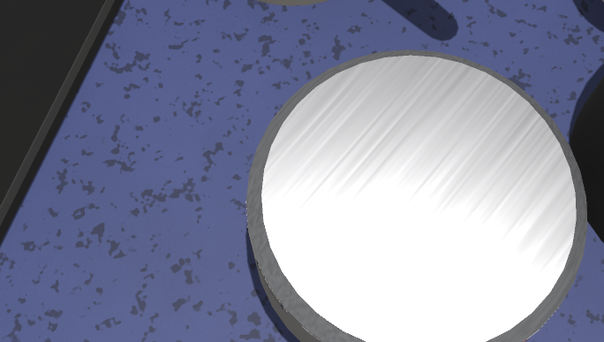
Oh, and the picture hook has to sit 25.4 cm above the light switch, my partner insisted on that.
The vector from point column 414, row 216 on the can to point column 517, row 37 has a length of 8.8 cm.
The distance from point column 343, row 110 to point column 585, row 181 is 7.4 cm.
